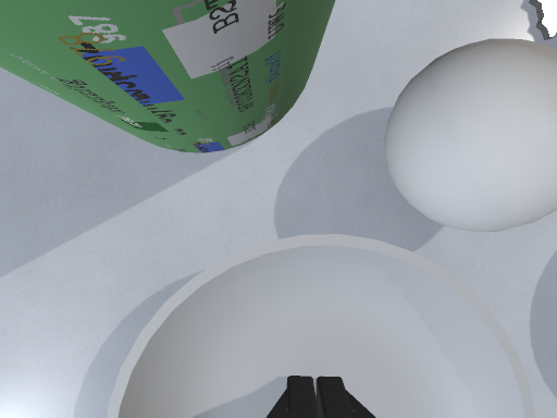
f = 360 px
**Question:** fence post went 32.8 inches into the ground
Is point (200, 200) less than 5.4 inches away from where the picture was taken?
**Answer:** yes

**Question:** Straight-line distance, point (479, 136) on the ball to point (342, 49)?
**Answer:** 2.4 inches

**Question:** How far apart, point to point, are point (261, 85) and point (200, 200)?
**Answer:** 2.3 inches

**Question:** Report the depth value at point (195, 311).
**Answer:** 3.9 inches

